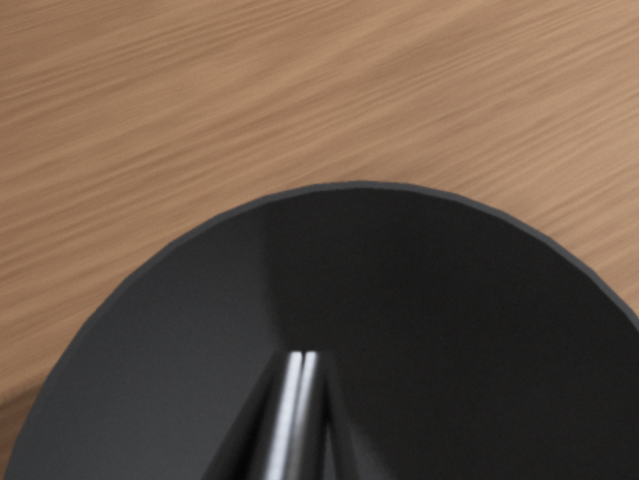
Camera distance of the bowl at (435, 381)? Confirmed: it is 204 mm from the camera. 204 mm.
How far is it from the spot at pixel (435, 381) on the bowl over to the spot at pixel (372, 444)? 34 mm.
